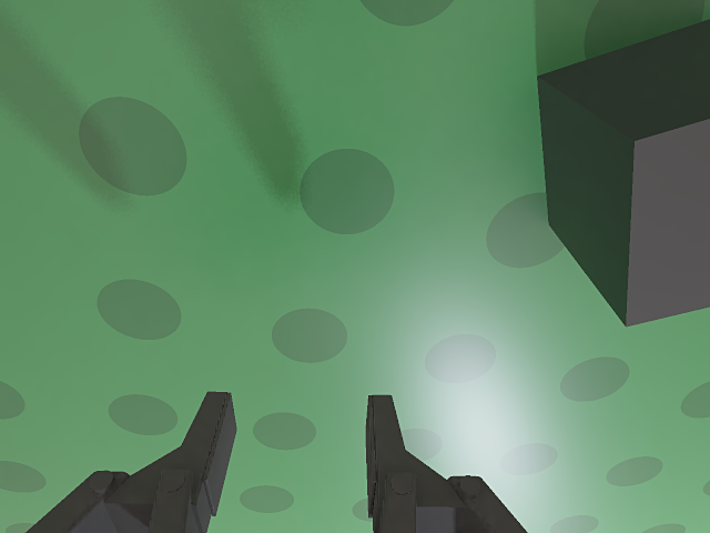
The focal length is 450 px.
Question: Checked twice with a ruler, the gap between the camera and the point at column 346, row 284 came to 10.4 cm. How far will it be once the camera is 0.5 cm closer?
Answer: 9.9 cm

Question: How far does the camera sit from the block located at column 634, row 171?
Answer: approx. 5.5 cm

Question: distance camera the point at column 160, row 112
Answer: approx. 8 cm

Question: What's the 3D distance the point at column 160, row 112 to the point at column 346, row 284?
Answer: approx. 5.1 cm

